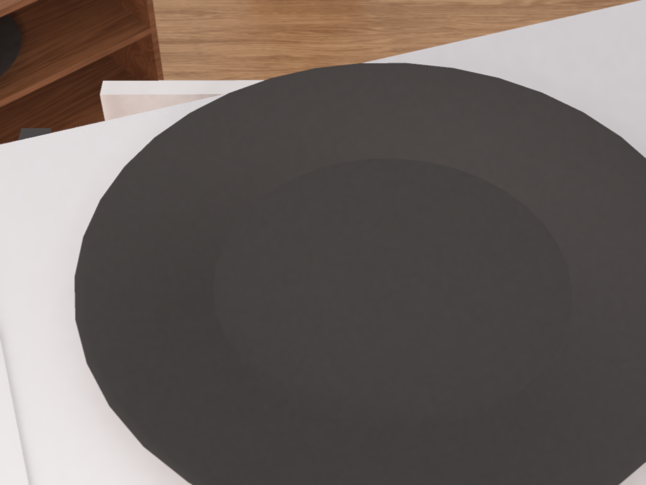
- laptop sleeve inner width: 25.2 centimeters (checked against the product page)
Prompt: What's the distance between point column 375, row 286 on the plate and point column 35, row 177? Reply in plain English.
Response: From point column 375, row 286 on the plate to point column 35, row 177 it is 16 centimeters.

